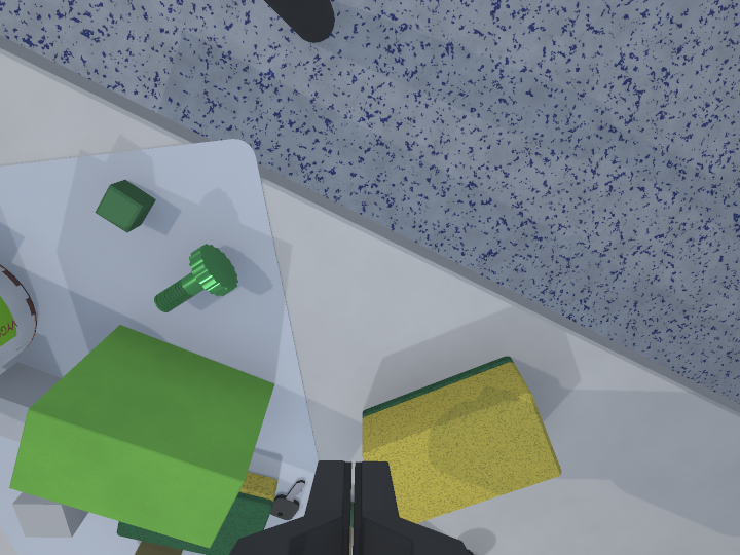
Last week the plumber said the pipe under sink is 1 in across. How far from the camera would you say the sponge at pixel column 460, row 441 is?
10 in
